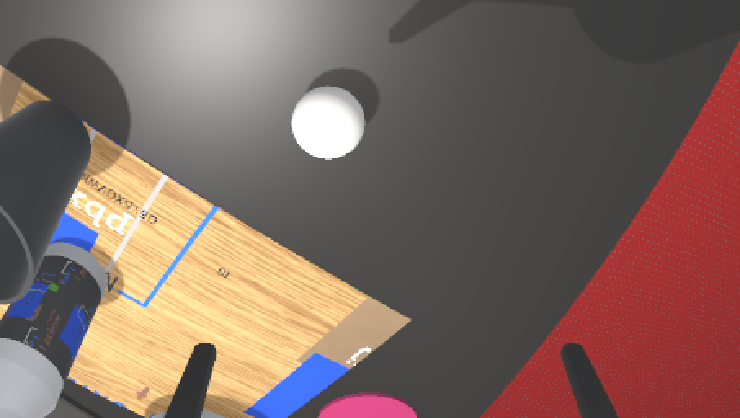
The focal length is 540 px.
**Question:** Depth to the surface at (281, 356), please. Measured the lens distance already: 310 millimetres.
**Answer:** 310 millimetres

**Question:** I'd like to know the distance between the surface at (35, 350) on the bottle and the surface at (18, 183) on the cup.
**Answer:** 87 millimetres

